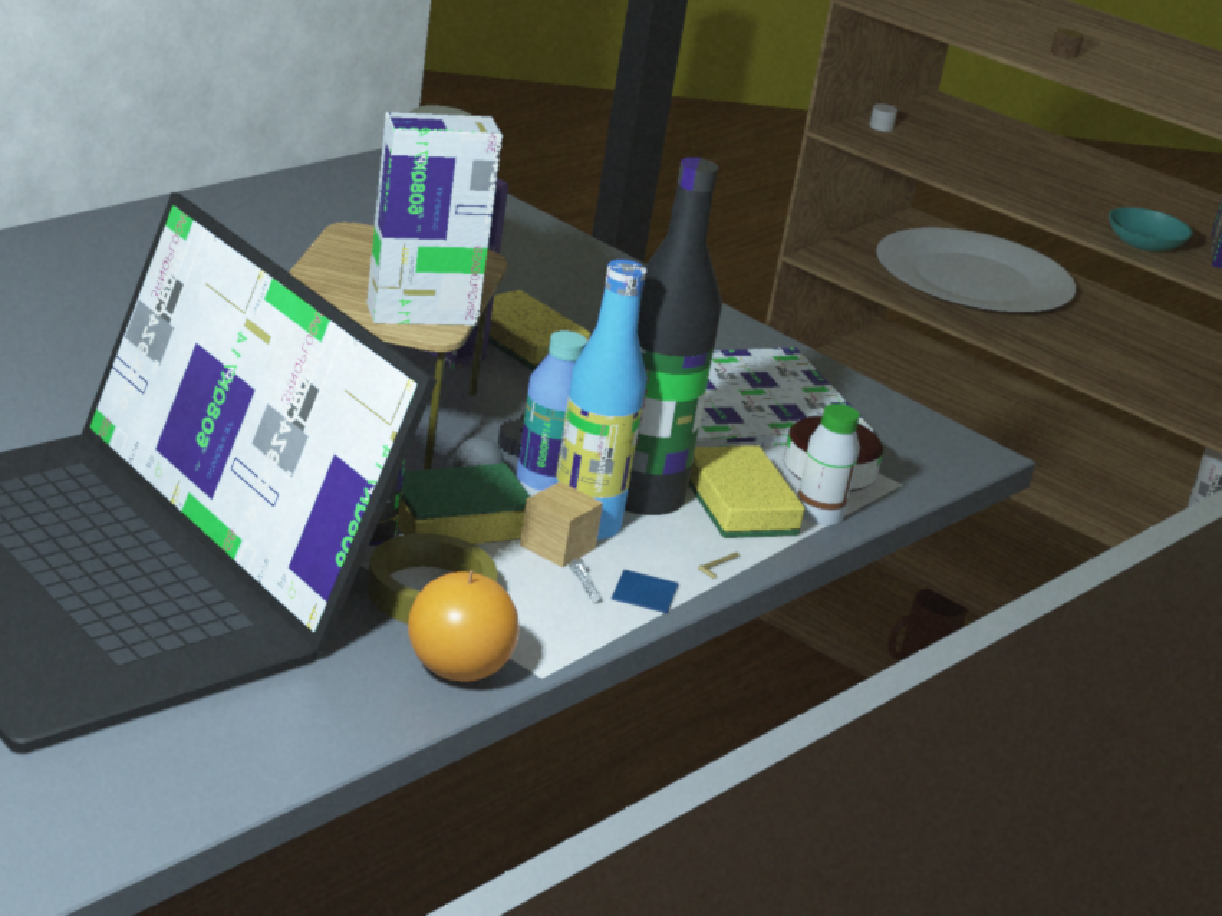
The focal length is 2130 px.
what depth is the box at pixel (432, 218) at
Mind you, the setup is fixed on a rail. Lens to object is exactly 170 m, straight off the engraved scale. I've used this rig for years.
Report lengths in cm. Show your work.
170 m can't be right, so I'll go by the picture.
Actual span: about 9.1 cm
Edge pixels: (377, 214), (488, 225)
Span in the image = sqrt((488 - 377)^2 + (225 - 214)^2) = 112 px
Distance = focal length * actual span / span in the image = 2130 * 9.1 / 112 = 173.1 cm
